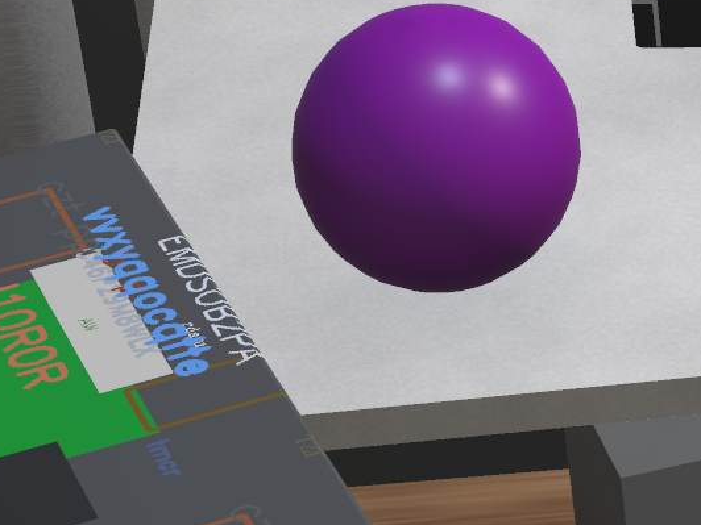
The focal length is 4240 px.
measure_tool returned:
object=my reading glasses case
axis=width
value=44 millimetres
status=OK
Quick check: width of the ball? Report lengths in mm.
46 millimetres

